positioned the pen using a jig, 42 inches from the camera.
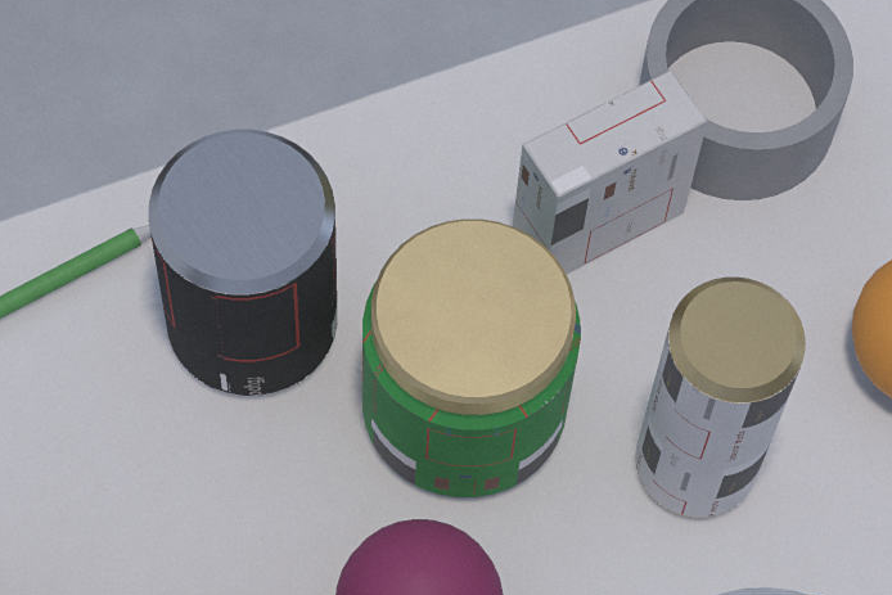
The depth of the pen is 42 inches.
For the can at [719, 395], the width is 2 inches.
